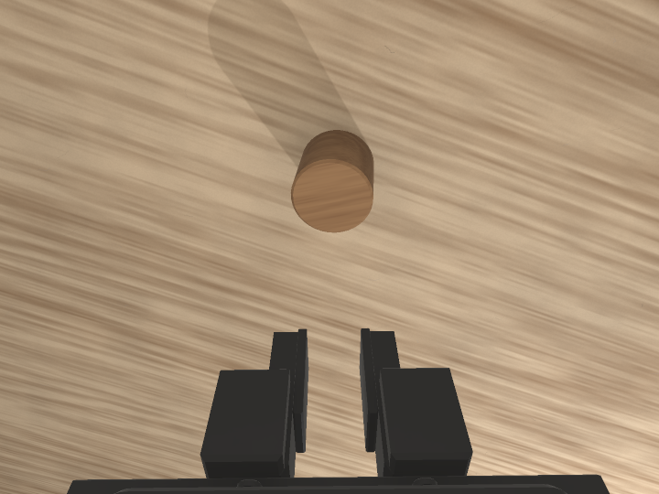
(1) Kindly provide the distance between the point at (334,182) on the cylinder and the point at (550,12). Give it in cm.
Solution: 12.4 centimeters
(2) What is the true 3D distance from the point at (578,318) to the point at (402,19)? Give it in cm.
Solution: 22 centimeters
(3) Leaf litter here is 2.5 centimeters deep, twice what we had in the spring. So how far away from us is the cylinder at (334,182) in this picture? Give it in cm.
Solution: 22.8 centimeters
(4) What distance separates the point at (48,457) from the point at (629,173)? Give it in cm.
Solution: 54 centimeters
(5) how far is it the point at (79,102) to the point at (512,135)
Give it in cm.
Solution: 23.2 centimeters
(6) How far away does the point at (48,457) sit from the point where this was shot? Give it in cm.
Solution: 46.5 centimeters
